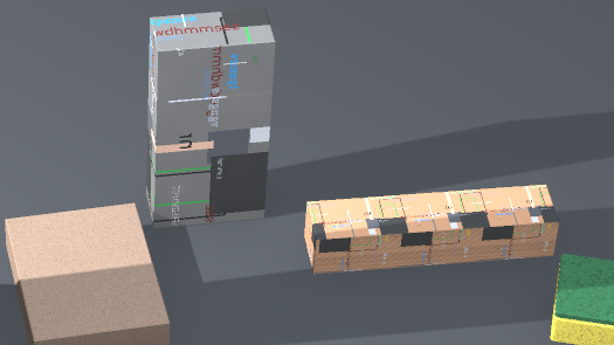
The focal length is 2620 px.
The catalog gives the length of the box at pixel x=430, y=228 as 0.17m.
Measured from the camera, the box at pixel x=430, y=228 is 1.76m away.
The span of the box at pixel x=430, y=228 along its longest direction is 0.17m.
